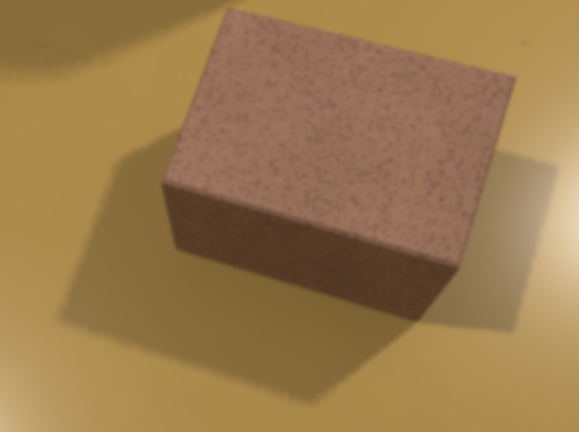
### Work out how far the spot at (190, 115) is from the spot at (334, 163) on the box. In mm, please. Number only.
34

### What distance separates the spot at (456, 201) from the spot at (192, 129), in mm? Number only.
59

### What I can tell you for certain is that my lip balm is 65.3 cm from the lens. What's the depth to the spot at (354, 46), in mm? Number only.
203

